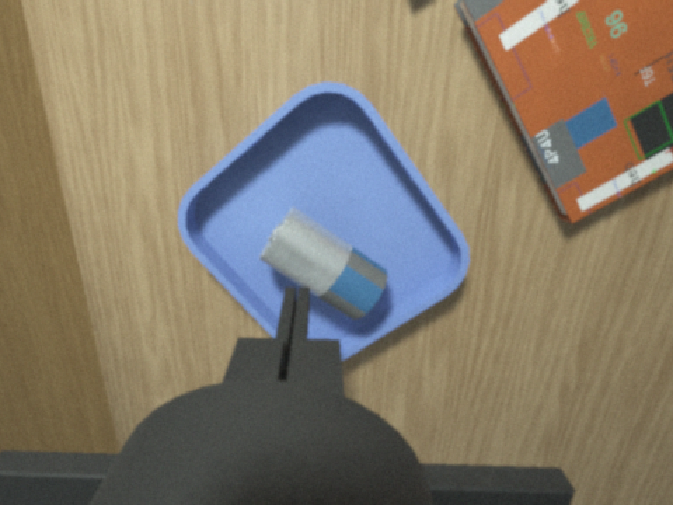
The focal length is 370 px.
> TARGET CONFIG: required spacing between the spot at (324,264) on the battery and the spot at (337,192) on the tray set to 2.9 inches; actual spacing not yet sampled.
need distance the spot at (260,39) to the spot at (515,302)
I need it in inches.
8 inches
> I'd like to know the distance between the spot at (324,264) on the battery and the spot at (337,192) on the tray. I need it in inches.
1.7 inches
